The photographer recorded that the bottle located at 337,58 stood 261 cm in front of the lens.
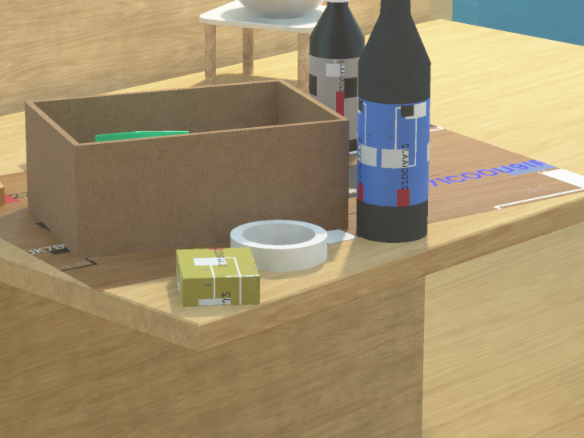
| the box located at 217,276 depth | 210 cm. |
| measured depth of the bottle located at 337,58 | 261 cm. |
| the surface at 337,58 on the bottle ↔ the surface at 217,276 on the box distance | 58 cm. |
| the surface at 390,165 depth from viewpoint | 228 cm. |
